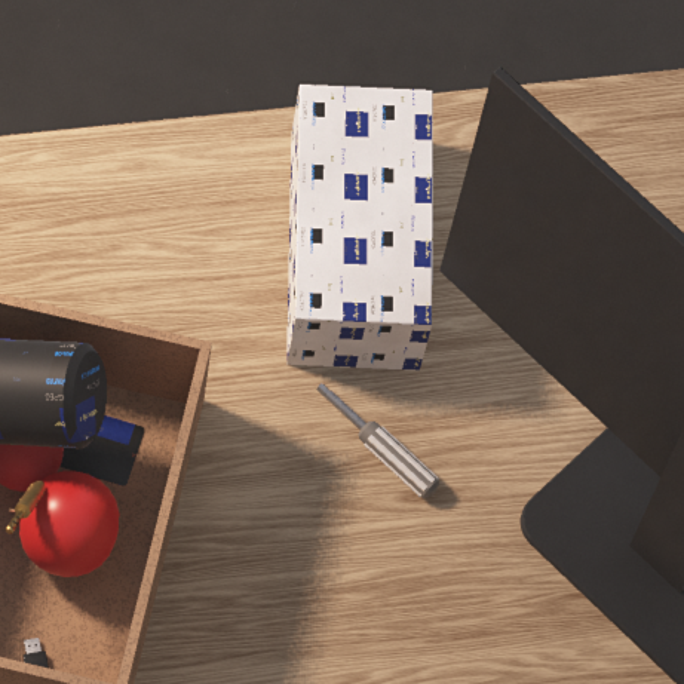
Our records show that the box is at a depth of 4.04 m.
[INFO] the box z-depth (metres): 4.04
